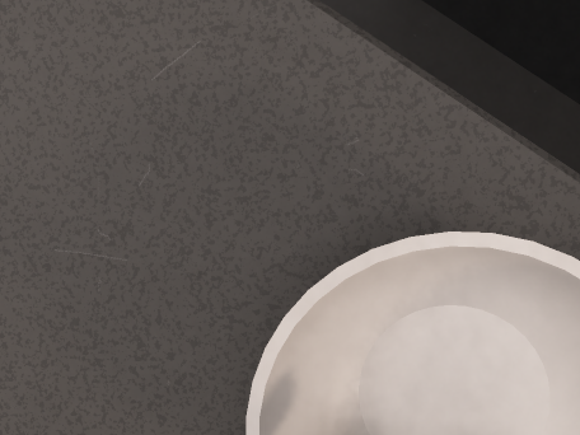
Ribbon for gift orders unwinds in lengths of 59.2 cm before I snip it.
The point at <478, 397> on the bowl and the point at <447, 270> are 3.7 cm apart.
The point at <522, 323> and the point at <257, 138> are 8.3 cm apart.
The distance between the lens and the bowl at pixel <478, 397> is 15.1 cm.
